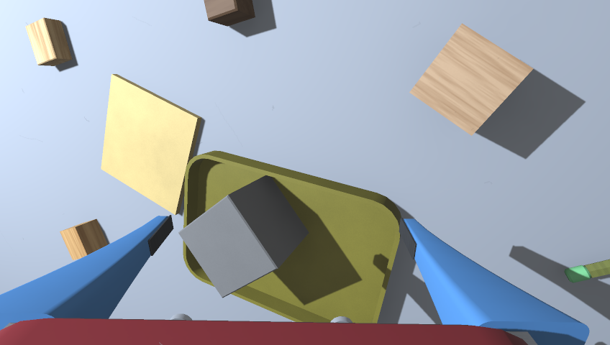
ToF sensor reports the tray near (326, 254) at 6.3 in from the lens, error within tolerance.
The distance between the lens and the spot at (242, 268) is 5.3 in.
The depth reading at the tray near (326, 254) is 6.3 in.
